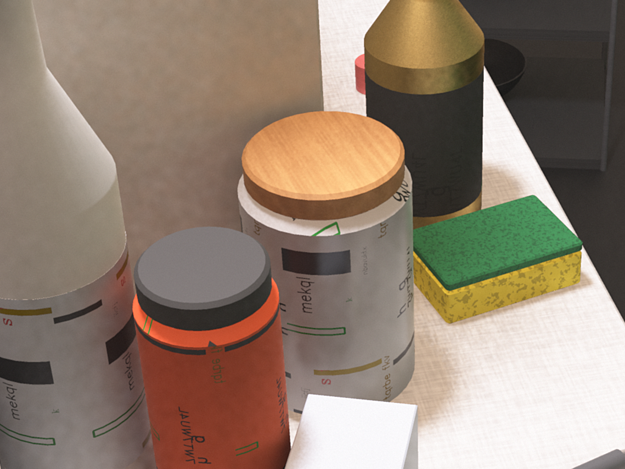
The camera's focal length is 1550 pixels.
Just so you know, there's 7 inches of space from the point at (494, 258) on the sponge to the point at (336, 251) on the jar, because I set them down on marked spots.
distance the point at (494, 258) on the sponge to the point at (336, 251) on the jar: 7 inches
